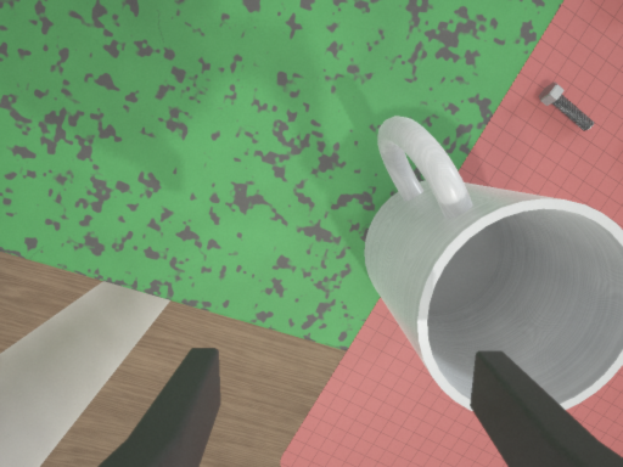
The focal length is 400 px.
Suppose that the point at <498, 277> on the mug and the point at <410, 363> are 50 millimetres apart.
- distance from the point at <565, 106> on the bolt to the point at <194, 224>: 143 millimetres
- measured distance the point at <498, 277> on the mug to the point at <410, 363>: 50 millimetres
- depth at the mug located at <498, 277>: 154 millimetres
